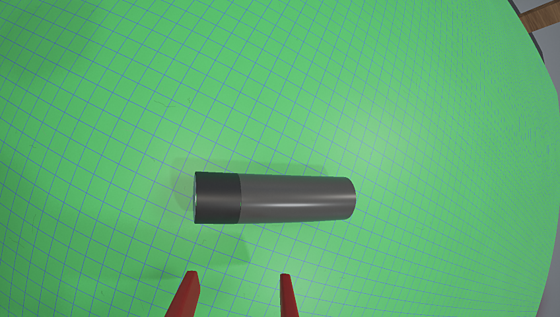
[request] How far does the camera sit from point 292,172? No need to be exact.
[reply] 13 cm
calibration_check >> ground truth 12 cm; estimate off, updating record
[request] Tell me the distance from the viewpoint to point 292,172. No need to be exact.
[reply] 12 cm
